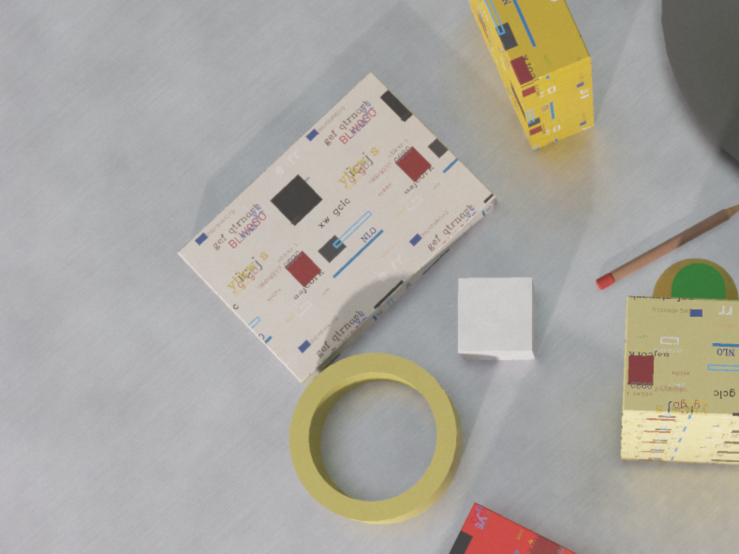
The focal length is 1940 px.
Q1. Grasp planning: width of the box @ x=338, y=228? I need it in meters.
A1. 0.116 m

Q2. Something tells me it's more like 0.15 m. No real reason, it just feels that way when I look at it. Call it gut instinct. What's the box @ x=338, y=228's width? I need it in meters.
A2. 0.116 m

